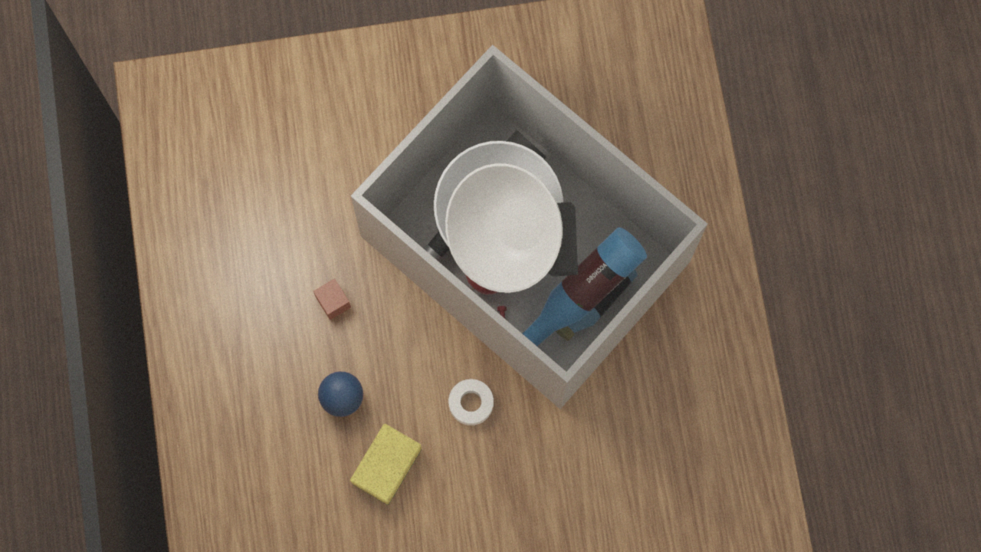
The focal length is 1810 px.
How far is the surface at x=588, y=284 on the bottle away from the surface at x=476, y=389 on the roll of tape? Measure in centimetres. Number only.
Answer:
24
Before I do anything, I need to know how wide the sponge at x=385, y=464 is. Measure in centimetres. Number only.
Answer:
7
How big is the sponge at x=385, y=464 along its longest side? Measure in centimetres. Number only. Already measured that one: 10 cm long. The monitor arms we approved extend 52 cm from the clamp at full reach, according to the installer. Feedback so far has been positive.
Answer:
10
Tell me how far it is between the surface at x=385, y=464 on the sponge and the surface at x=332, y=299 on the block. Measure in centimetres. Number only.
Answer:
26
